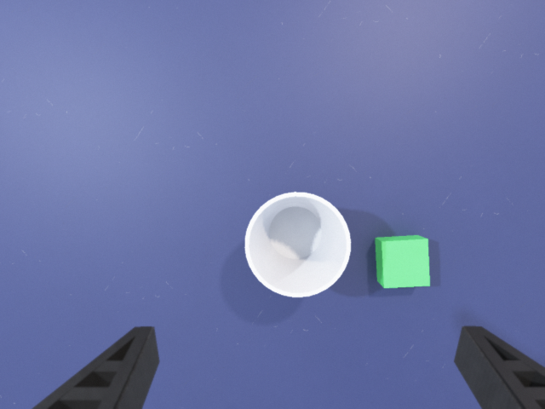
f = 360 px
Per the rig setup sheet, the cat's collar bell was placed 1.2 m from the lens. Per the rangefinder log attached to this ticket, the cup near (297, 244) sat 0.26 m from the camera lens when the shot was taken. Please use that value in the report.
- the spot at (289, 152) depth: 0.26 m
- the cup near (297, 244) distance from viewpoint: 0.26 m
